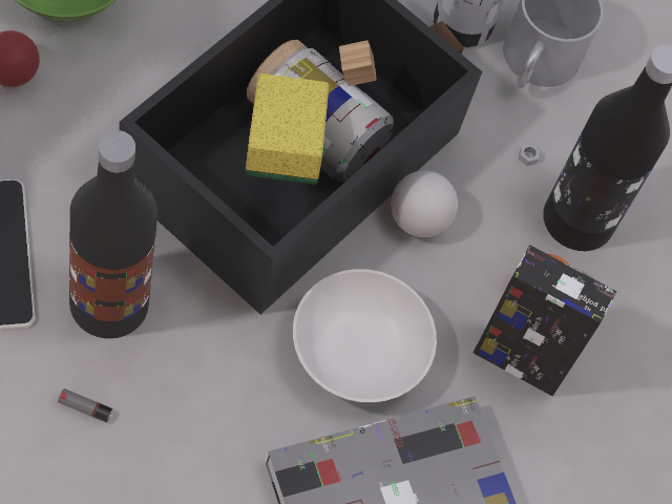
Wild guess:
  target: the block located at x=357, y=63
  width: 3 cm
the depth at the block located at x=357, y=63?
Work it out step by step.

Physical span ≈ 3.2 cm
Opposite edges: (341, 66), (373, 60)
Span in the image = √((373 - 341)² + (66 - 60)²) = 33 px
Focal length ≈ 1750 px
Depth = focal length × physical span / span in the image = 1750 × 3.2 / 33 = 169.7 cm
